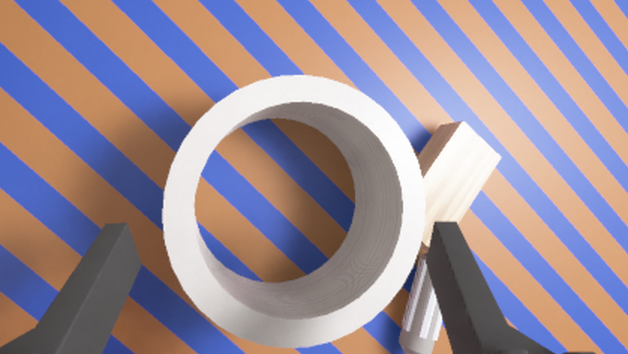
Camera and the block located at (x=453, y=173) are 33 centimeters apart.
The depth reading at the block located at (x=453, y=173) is 33 centimeters.
